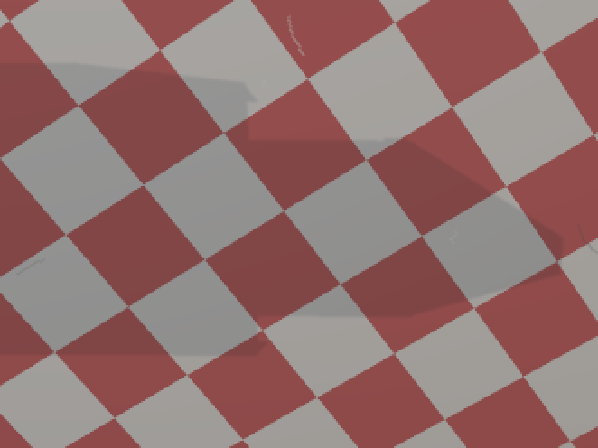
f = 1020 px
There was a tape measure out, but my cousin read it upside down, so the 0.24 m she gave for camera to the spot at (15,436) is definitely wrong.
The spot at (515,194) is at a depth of 0.147 m.
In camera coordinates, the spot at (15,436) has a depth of 0.173 m.
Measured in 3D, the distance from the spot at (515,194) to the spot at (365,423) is 0.046 m.
